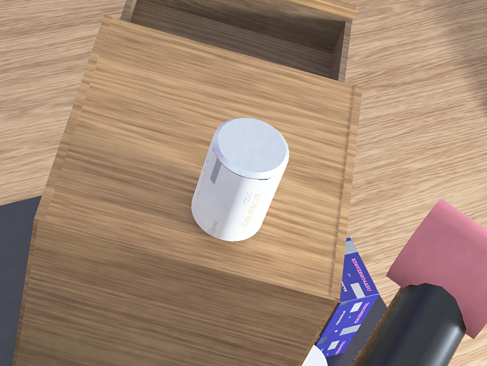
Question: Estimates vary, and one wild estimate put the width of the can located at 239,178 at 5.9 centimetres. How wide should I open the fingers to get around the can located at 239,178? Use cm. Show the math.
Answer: Distance ~ 104.3 cm
Endpoints: (203, 165), (273, 194)
Size in the image = sqrt((273 - 203)**2 + (194 - 165)**2) = 76 px
Focal length ~ 1100 px
Physical size = distance * size in the image / focal length = 104.3 * 76 / 1100 = 7.2 cm
